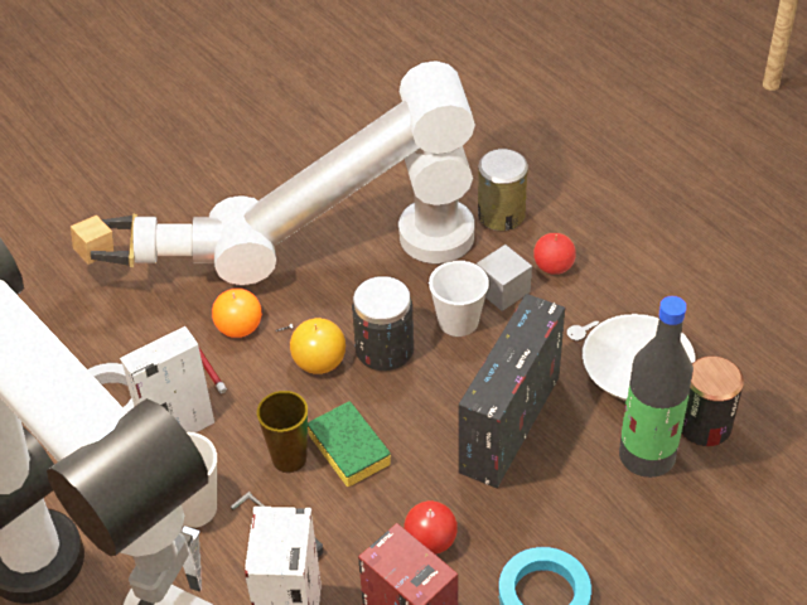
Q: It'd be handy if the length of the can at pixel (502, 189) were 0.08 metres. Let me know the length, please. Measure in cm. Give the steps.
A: Distance from the camera ≈ 214.6 cm
Opposite edges: (503, 149), (503, 230)
Span in the image = 230 − 149 = 81 px
Focal length ≈ 1400 px
True span = distance from the camera × span in the image / focal length = 214.6 × 81 / 1400 = 12.4 cm
